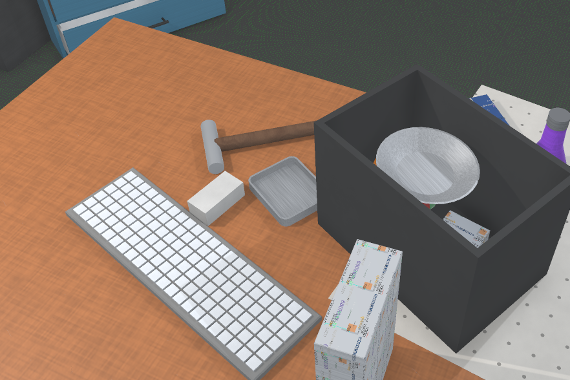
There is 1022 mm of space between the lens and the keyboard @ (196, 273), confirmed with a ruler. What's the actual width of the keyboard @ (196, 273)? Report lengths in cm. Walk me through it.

Distance from the camera = 102.2 cm (from the question)
Edges: (161, 301), (220, 236)
Size in the image = √((220 - 161)² + (301 - 236)²) = 88 px
Focal length ≈ 690 px
True size = distance from the camera × size in the image / focal length = 102.2 × 88 / 690 = 13.0 cm
